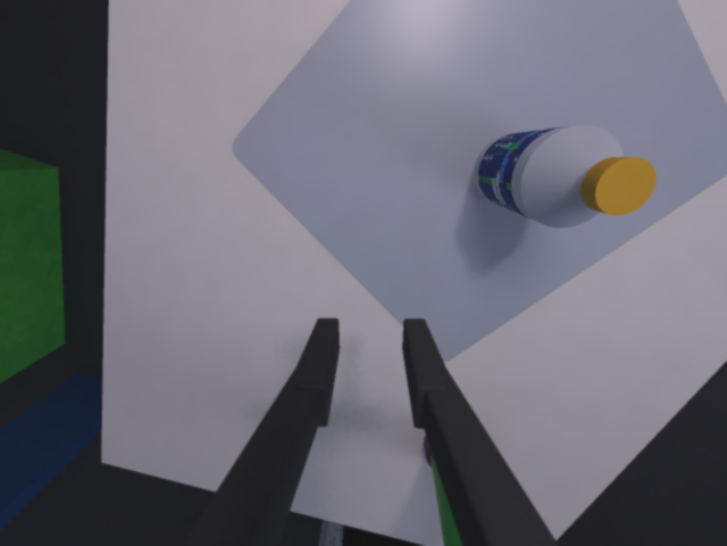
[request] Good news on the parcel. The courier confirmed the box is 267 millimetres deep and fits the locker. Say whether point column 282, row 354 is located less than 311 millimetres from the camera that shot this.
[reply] No.
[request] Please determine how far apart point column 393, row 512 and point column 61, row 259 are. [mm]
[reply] 1575 millimetres.
